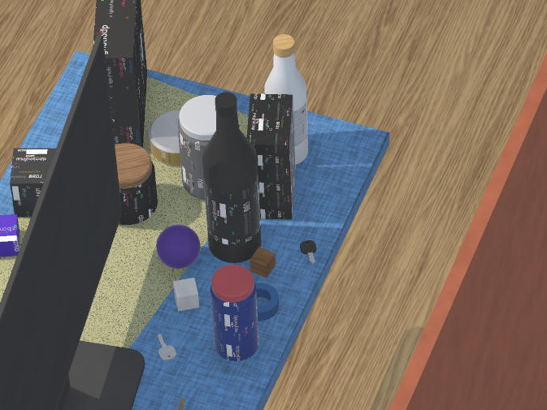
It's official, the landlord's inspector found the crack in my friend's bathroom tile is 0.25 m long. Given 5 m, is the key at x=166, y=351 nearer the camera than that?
yes
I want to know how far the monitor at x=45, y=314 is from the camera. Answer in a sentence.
Its depth is about 3.7 m.
